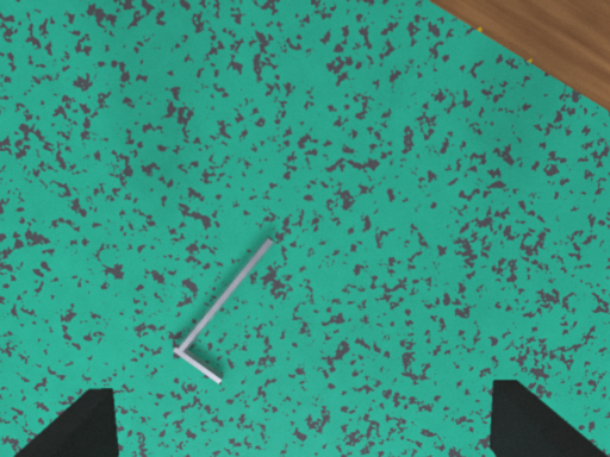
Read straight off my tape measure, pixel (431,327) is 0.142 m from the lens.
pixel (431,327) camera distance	0.142 m
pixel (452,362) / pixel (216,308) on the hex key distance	0.095 m
